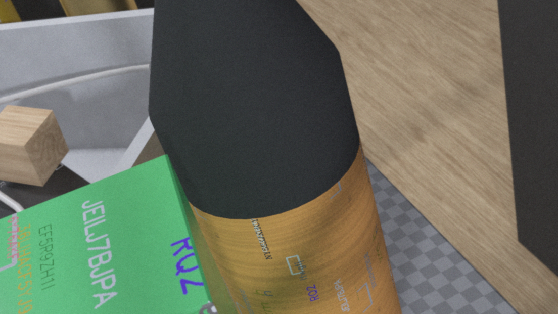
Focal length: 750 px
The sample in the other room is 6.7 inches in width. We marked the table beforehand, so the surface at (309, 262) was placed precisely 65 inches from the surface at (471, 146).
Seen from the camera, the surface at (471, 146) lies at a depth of 77.8 inches.
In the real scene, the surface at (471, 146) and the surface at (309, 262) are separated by 65 inches, point to point.
